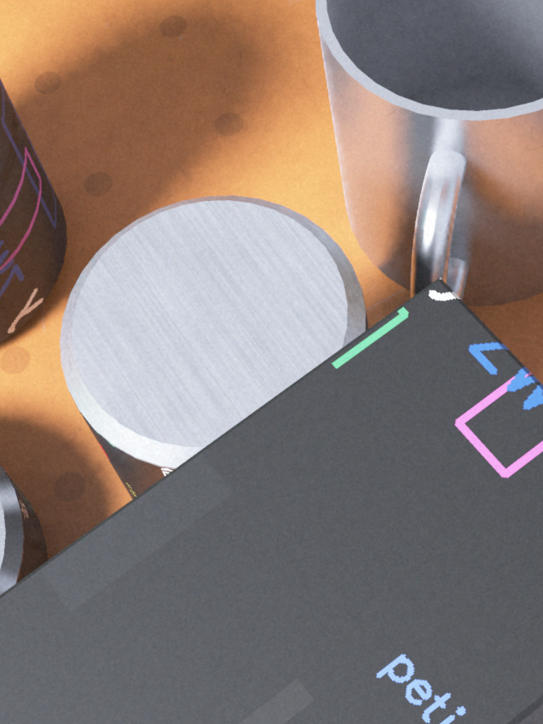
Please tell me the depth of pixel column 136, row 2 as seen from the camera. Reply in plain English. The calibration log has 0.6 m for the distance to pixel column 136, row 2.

Depth: 0.6 m.

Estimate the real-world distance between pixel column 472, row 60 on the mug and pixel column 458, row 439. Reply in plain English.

0.341 m

